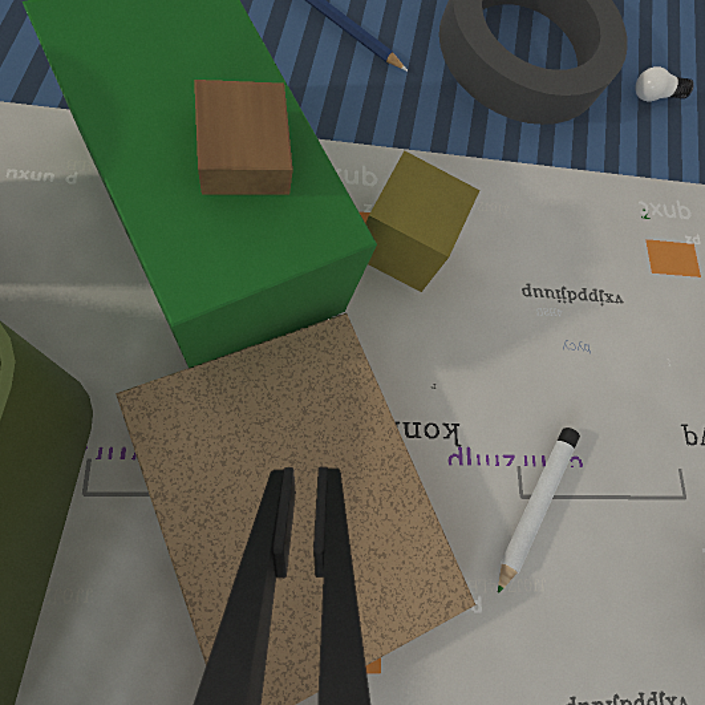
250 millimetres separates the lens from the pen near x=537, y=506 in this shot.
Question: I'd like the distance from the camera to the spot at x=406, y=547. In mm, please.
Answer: 222 millimetres

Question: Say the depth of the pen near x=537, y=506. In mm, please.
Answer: 250 millimetres

